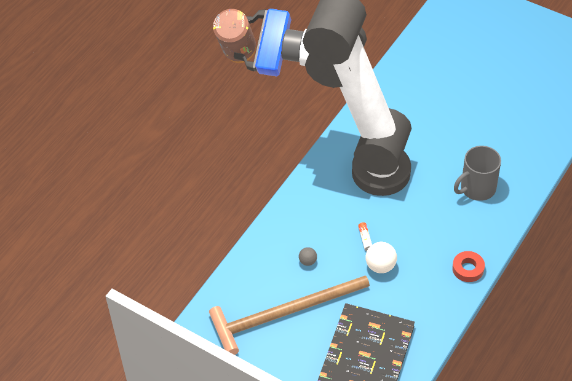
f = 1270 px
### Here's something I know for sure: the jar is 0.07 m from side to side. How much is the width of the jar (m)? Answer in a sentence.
That's given as 0.07 m.

